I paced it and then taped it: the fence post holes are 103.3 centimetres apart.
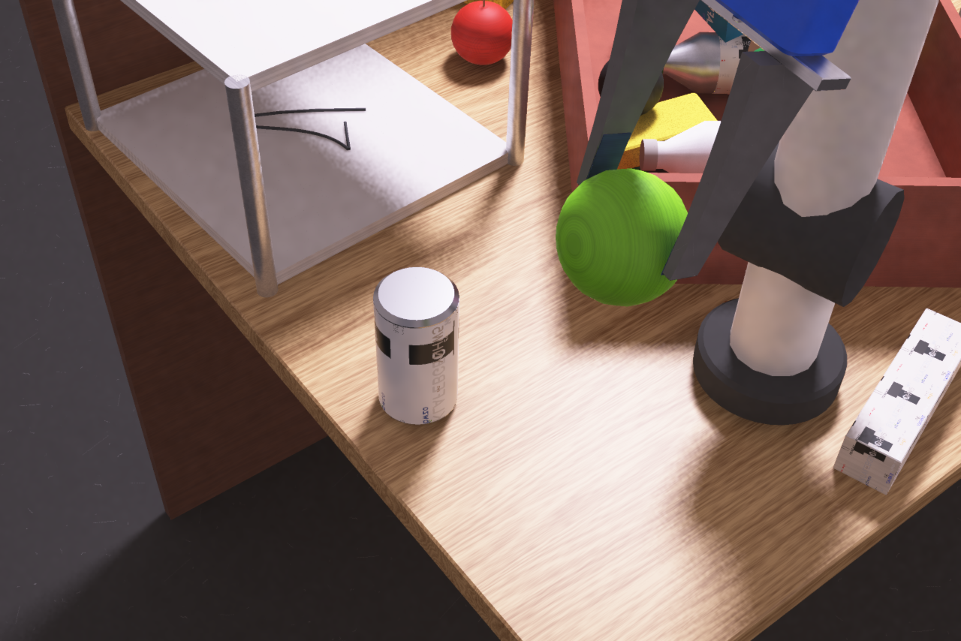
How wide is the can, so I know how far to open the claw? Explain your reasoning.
Depth ≈ 90.1 cm
Edges: (375, 346), (458, 346)
Apparent size = 458 − 375 = 83 px
Focal length ≈ 1160 px
Actual size = depth × apparent size / focal length = 90.1 × 83 / 1160 = 6.4 cm
